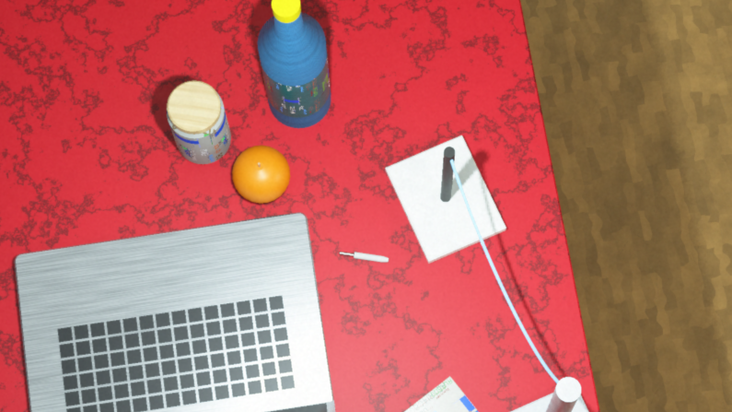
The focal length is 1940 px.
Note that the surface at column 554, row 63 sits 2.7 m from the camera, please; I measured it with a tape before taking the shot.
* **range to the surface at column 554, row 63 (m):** 2.7
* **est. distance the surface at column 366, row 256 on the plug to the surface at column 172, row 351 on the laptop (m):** 0.21
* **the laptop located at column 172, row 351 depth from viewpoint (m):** 1.85
